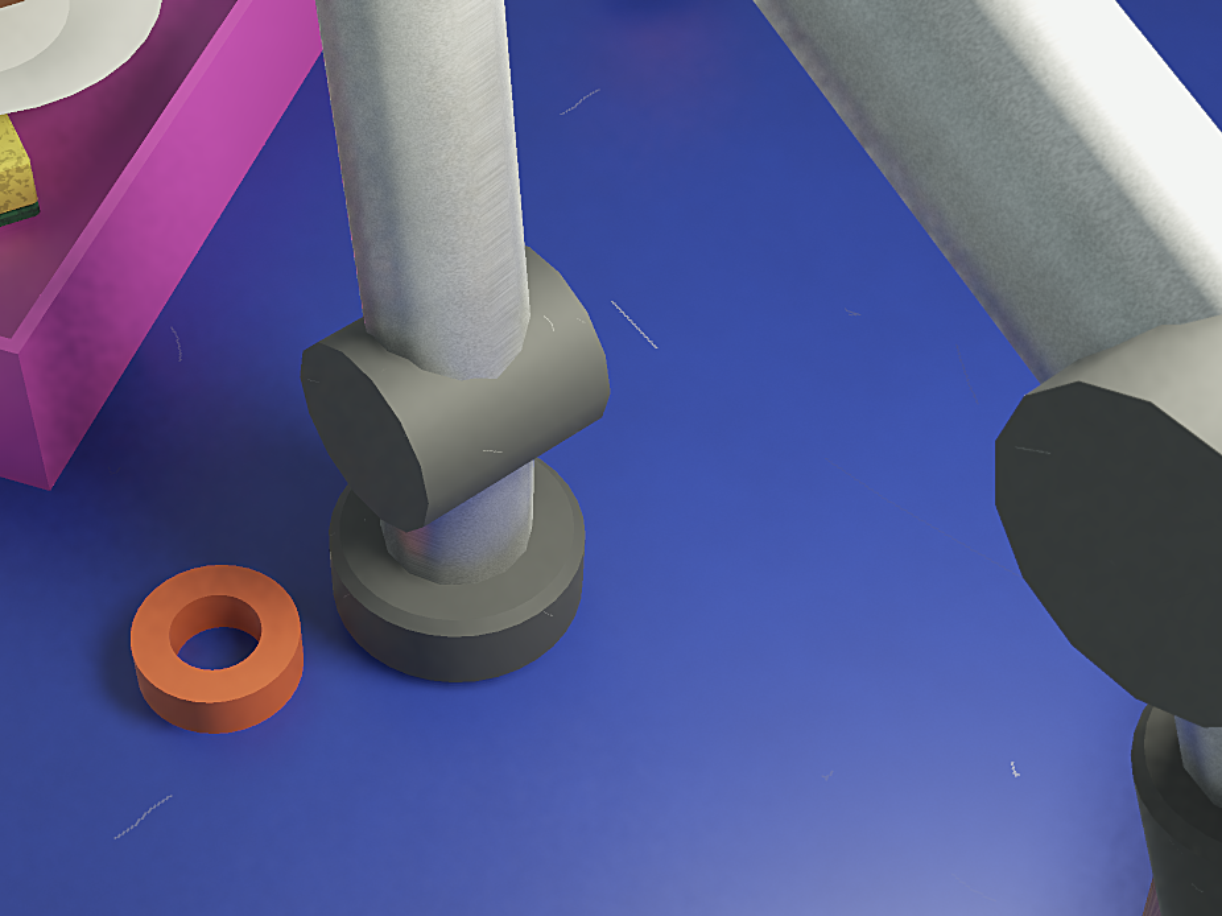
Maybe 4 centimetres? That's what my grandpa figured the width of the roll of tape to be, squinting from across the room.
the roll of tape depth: 76 centimetres
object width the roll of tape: 6 centimetres
